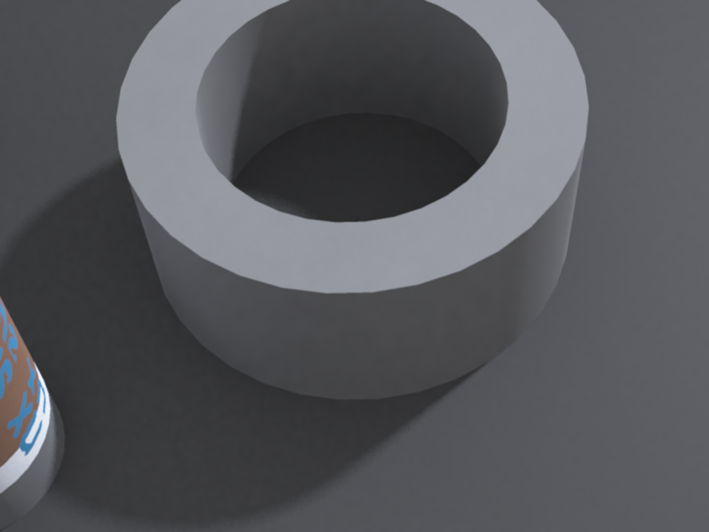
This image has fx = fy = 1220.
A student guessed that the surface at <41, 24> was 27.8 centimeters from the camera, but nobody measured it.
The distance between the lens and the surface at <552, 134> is 28.7 centimeters.
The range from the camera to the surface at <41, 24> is 38.5 centimeters.
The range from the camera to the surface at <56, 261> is 33.2 centimeters.
